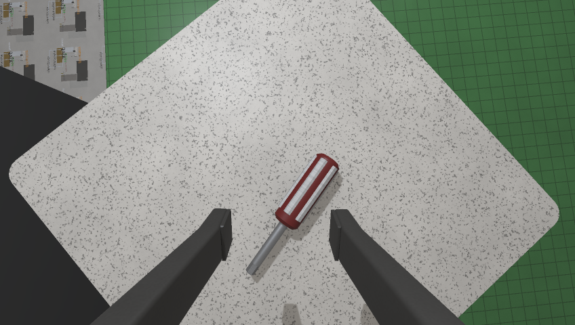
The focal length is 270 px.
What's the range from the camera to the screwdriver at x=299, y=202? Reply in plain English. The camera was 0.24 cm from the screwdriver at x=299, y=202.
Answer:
0.24 cm can't be right. It looks like about 0.238 meters.
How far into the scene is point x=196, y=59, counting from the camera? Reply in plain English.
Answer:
Roughly 0.274 meters from the viewpoint.
